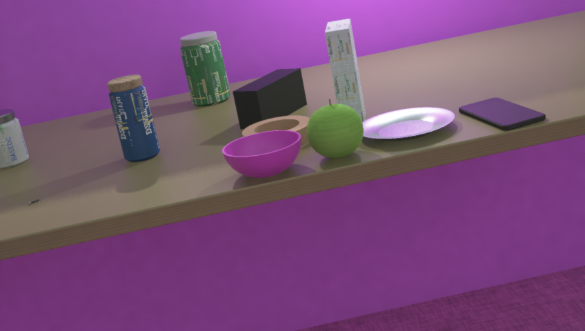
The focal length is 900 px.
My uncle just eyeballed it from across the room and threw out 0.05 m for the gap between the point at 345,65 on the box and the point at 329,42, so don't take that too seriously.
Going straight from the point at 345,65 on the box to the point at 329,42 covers 0.04 m.
